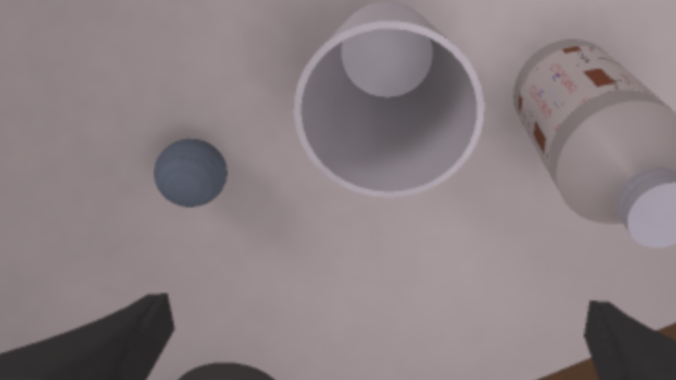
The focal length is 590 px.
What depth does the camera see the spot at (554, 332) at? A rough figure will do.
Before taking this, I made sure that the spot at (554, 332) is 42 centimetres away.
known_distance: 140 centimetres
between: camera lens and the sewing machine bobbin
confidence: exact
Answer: 42 centimetres
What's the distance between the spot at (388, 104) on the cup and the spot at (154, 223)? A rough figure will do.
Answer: Approximately 17 centimetres
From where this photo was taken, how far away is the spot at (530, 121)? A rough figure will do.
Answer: Approximately 29 centimetres
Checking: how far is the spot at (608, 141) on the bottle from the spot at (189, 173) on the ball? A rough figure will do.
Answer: Approximately 21 centimetres
